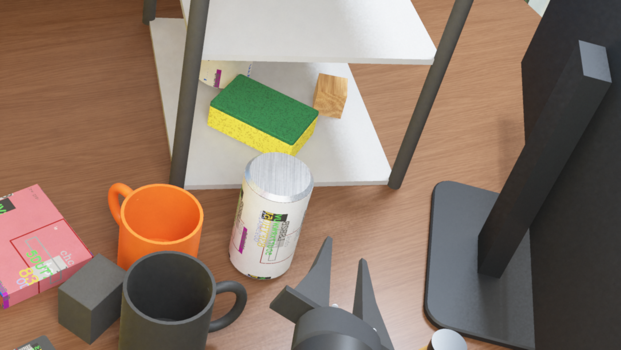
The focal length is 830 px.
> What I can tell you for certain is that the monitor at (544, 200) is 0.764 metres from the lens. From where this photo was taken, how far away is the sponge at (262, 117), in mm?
Roughly 894 millimeters.
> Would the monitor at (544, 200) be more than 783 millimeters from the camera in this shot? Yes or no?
No.
